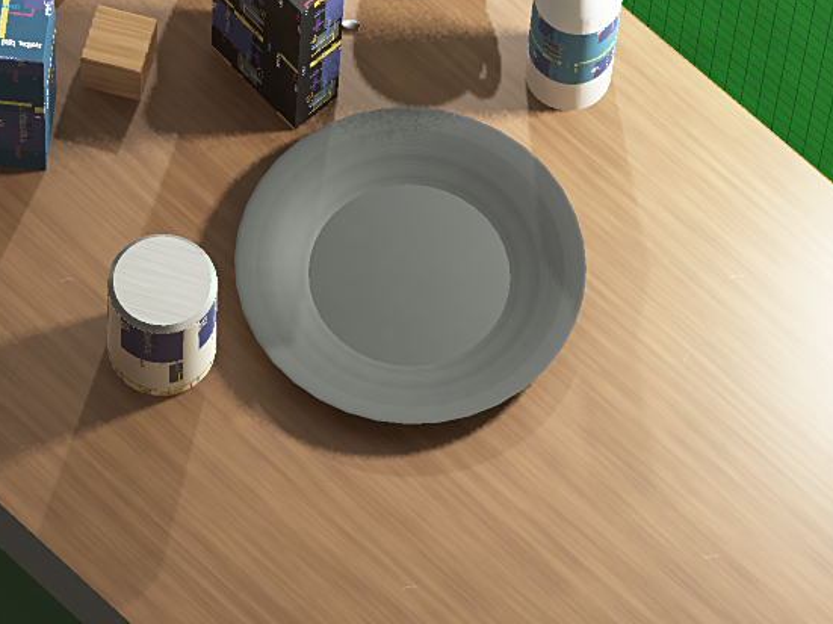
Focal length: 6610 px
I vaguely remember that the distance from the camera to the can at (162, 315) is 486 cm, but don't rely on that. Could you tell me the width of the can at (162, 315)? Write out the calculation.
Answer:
Depth ~ 443.0 cm
Edge pixels: (108, 315), (215, 315)
Apparent size = 215 - 108 = 107 px
True size = depth * apparent size / focal length = 443.0 * 107 / 6610 = 7.2 cm
